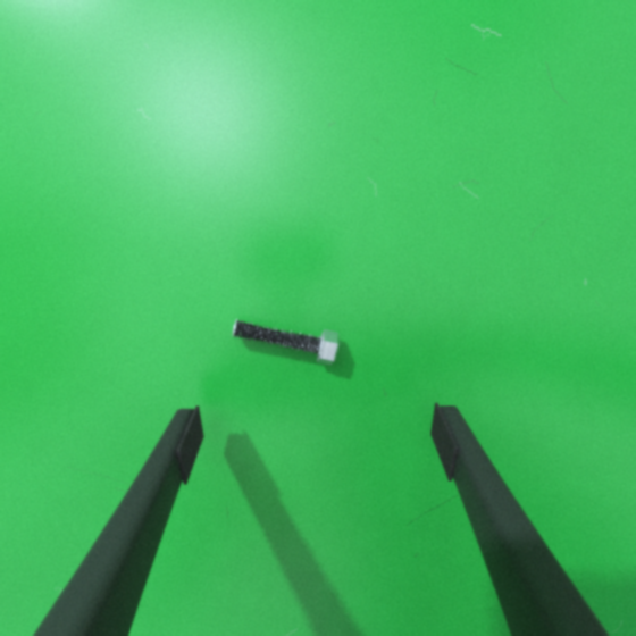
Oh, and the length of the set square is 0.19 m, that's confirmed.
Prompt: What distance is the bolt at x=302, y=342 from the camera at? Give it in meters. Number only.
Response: 0.121

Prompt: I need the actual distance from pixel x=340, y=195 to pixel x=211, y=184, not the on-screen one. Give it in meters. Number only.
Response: 0.039

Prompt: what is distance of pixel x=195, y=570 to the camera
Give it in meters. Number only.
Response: 0.138

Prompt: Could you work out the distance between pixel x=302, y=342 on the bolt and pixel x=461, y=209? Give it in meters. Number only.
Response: 0.065

